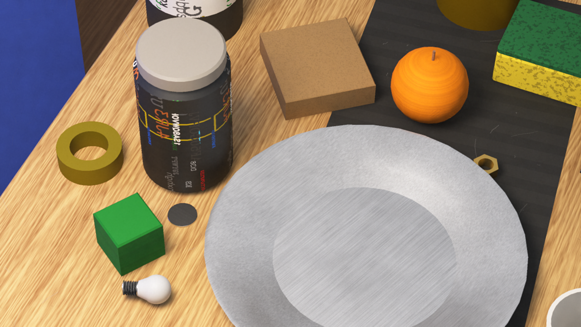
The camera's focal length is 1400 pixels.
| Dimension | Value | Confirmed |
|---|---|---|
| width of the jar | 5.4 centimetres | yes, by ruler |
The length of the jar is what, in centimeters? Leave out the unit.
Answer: 10.7
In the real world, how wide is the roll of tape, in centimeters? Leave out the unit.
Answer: 3.9
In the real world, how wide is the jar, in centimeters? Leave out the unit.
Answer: 5.4
